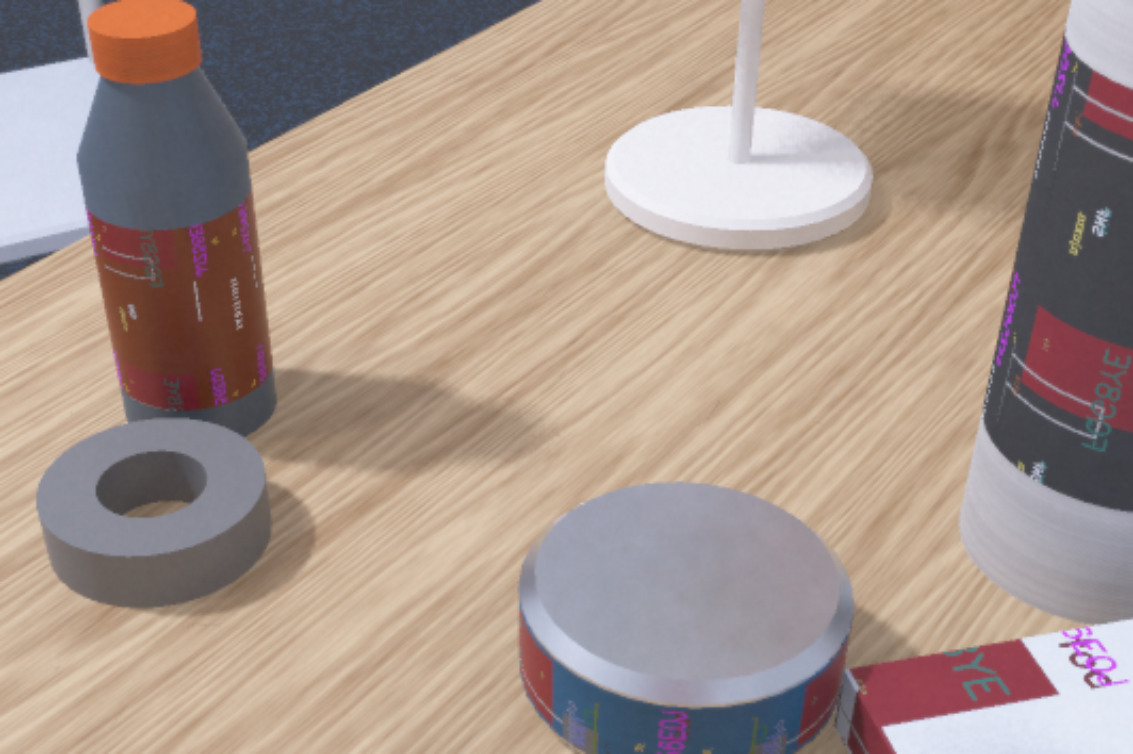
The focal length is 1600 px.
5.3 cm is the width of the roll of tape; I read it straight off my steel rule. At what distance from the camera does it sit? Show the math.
Physical size = 5.3 cm (your figure)
Endpoints: (43, 531), (267, 494)
Size in the image = sqrt((267 - 43)^2 + (531 - 494)^2) = 227 px
Distance from the camera = focal length * physical size / size in the image = 1600 * 5.3 / 227 = 37.4 cm
